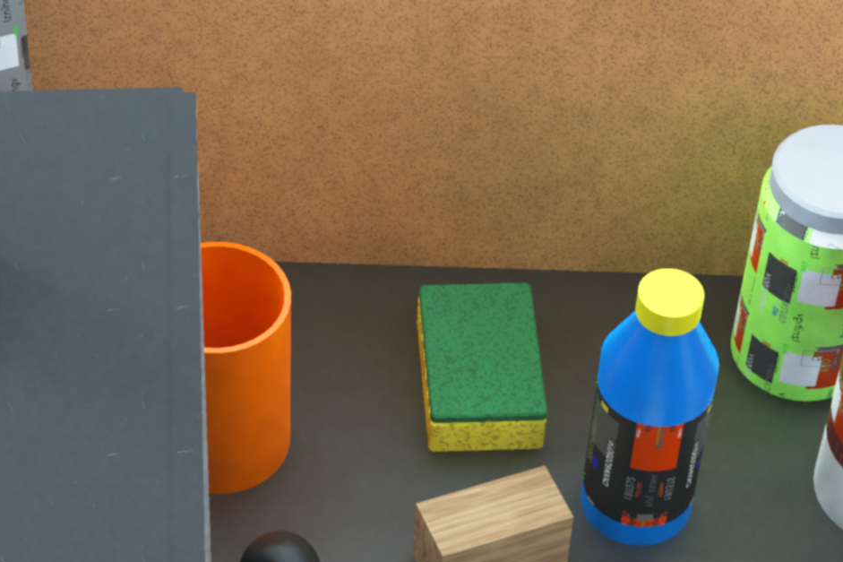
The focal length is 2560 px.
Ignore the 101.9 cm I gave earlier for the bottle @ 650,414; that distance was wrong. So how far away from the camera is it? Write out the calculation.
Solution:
True span ≈ 5.4 cm
Edges: (595, 397), (709, 415)
Apparent span = √((709 − 595)² + (415 − 397)²) = 115 px
Distance from the camera = focal length × true span / apparent span = 2560 × 5.4 / 115 = 120.2 cm
